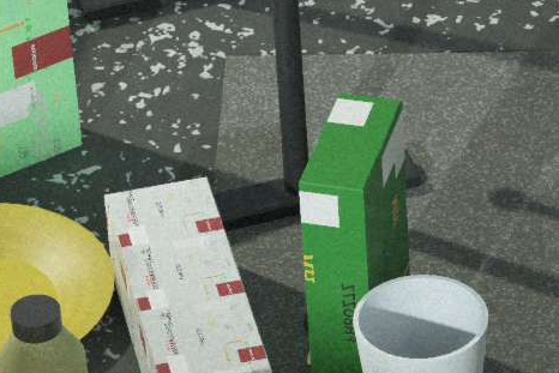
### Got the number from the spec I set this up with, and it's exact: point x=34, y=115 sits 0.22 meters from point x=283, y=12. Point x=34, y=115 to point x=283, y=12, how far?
0.22 meters

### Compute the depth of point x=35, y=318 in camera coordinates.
~2.39 meters

